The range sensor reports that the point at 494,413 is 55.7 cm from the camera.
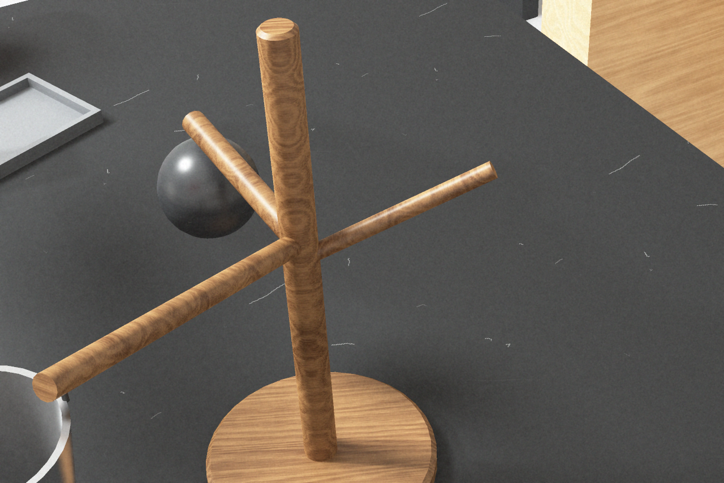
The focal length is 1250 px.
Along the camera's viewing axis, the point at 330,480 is 51.7 cm out.
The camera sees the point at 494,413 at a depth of 55.7 cm.
